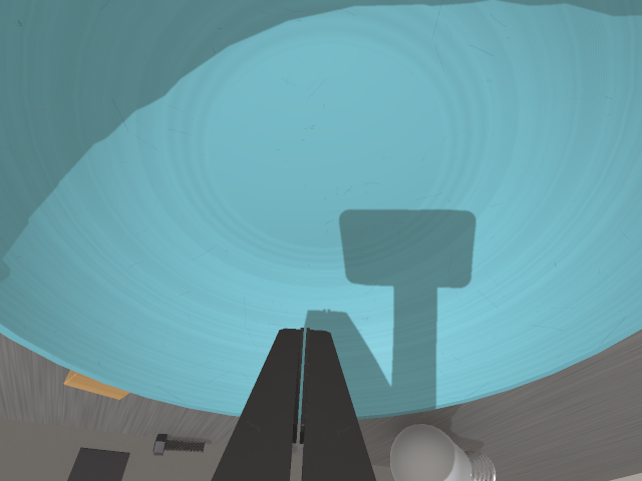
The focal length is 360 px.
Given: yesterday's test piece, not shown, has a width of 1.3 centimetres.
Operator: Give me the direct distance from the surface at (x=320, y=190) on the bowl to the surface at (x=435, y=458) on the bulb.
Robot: ~21.1 centimetres
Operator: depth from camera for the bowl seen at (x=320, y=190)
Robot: Estimated at 11.1 centimetres.
